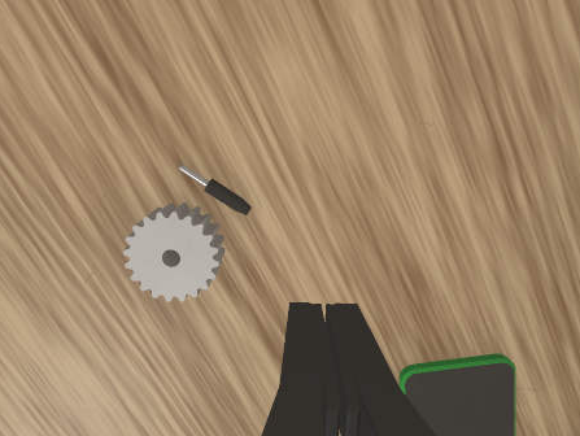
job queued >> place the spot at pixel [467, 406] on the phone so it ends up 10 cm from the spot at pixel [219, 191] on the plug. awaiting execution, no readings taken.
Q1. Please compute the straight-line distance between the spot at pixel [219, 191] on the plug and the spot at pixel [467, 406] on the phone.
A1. 20.7 cm.

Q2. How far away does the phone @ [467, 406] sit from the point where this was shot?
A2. 25 cm.

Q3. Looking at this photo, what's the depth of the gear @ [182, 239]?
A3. 20.3 cm.

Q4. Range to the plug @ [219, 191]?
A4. 21.2 cm.

